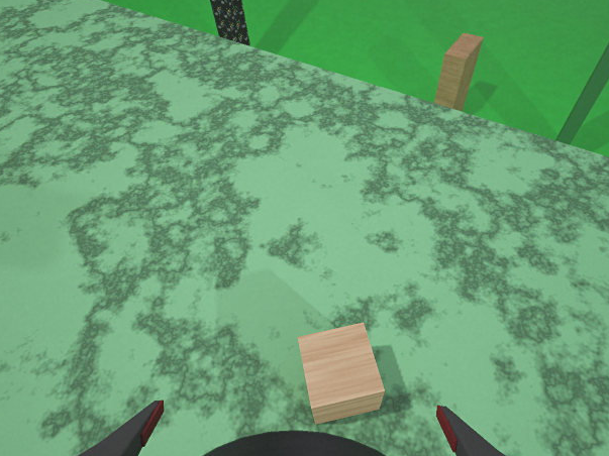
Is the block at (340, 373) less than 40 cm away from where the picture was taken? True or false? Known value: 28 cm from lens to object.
true

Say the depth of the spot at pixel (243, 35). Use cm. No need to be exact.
207 cm

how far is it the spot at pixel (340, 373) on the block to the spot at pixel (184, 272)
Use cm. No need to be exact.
21 cm

